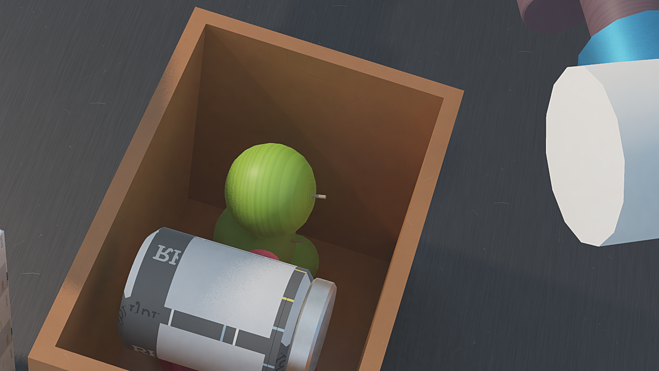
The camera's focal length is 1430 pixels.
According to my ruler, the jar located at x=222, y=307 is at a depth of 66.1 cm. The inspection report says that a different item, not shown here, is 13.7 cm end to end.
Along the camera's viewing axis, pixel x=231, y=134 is 83.7 cm out.
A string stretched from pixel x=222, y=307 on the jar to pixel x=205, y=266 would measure 2.2 cm.
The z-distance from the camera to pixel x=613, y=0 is 66.1 cm.
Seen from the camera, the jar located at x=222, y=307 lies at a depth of 66.1 cm.
